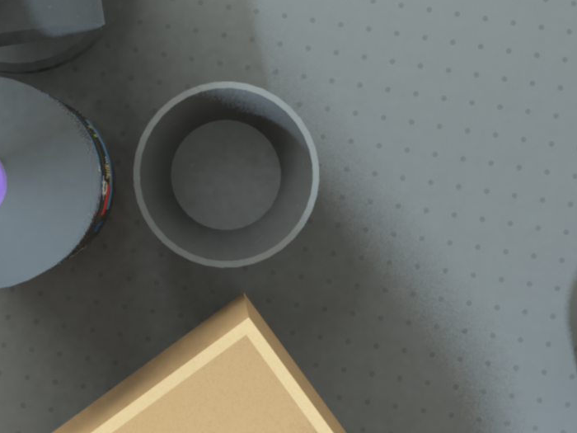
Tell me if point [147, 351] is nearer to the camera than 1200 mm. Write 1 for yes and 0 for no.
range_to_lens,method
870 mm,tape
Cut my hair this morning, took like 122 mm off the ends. 1
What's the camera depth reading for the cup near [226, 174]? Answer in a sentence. The distance between the lens and the cup near [226, 174] is 867 mm.
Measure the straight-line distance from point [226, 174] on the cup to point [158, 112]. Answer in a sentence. In the real scene, point [226, 174] on the cup and point [158, 112] are separated by 65 mm, point to point.
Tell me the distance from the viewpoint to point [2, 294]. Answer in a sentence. Point [2, 294] has a depth from the camera of 868 mm.
